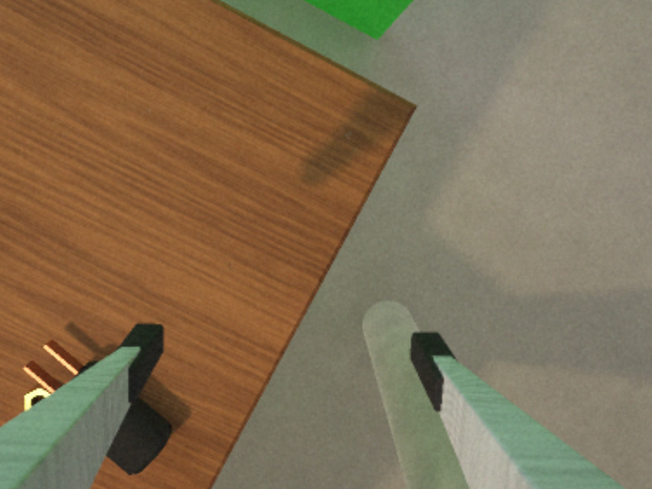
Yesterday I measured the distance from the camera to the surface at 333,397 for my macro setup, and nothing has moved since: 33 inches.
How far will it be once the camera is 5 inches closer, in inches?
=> It works out to 28 inches.
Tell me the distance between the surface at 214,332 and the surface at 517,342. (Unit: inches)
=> It comes to 28.2 inches.
